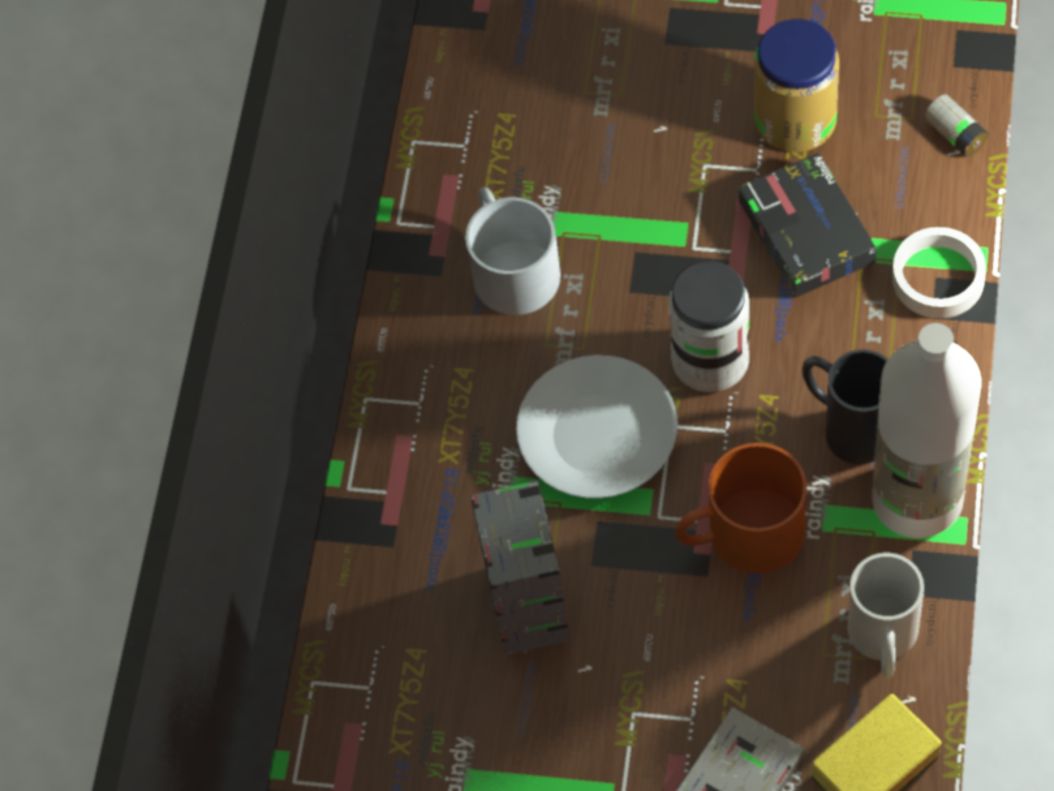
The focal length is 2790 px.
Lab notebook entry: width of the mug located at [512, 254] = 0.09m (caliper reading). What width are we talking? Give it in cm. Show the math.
Real size: about 9.0 cm (given)
There's nothing to calculate: the width is 9.0 cm.
